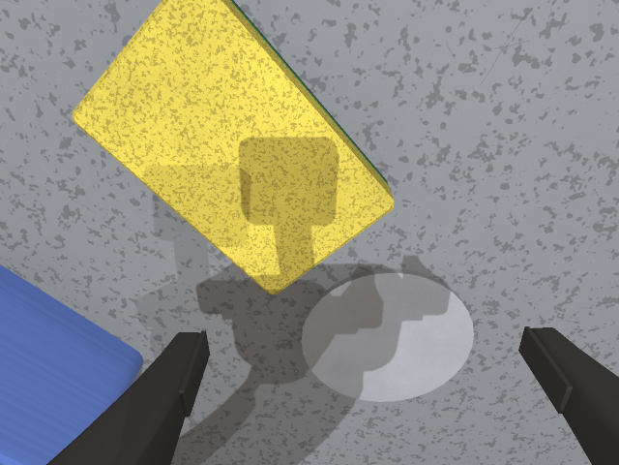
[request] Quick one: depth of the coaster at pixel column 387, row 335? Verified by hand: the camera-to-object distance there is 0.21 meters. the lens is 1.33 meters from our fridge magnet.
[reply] Based on your figure, 0.21 meters.
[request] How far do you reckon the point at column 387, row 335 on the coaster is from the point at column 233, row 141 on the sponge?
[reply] I get 0.127 meters.
